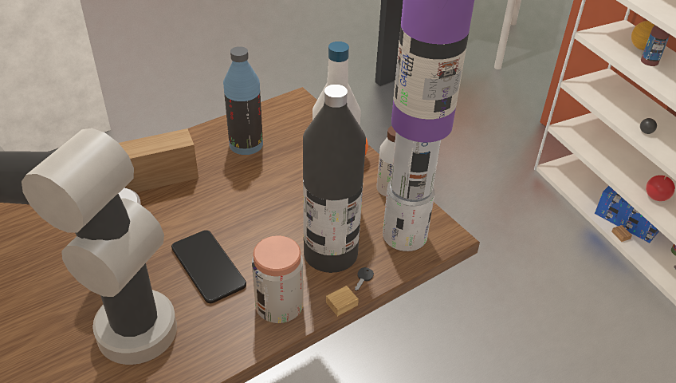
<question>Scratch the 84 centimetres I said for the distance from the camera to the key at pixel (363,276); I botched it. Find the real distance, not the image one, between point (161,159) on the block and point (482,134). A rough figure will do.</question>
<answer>around 149 centimetres</answer>
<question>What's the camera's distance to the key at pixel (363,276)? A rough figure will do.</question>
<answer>around 109 centimetres</answer>
